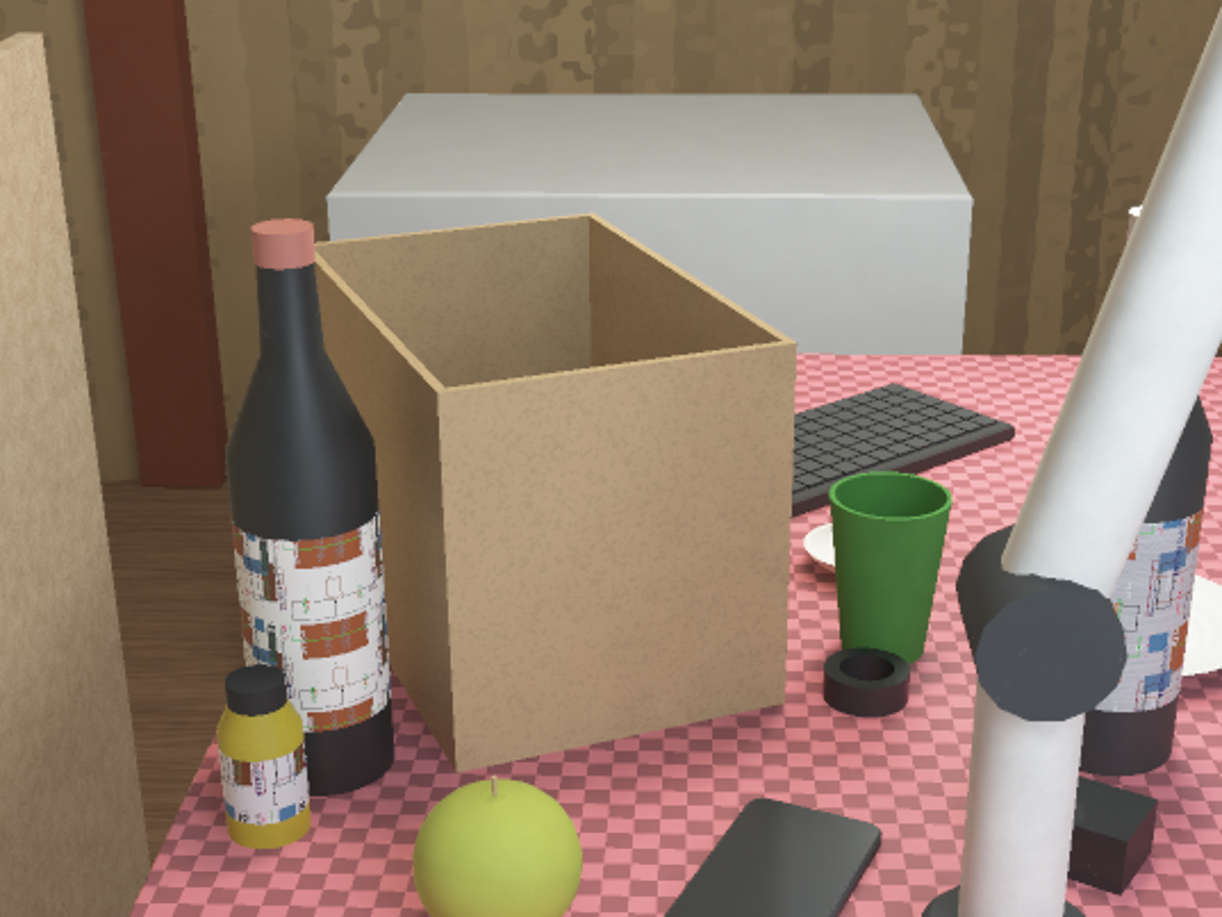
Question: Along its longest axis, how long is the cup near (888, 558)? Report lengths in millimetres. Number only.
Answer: 108

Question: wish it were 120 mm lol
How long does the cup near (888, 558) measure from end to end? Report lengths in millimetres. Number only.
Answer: 108

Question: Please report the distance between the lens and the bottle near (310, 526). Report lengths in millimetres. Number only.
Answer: 928

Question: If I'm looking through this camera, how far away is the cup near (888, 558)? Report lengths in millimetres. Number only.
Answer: 1081

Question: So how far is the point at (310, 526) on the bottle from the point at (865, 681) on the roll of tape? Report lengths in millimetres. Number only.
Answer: 337

